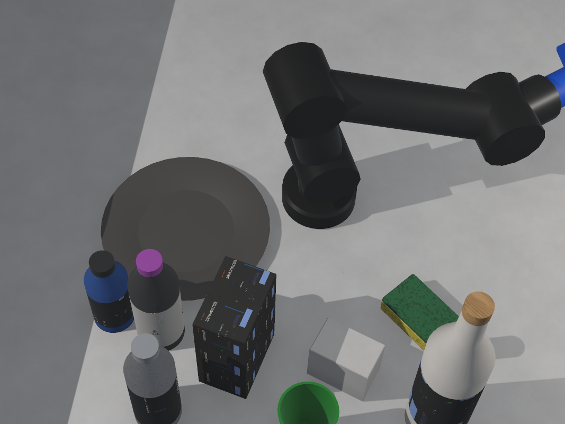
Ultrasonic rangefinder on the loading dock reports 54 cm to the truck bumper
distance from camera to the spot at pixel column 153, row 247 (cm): 141
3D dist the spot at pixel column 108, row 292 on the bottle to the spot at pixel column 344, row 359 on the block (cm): 29
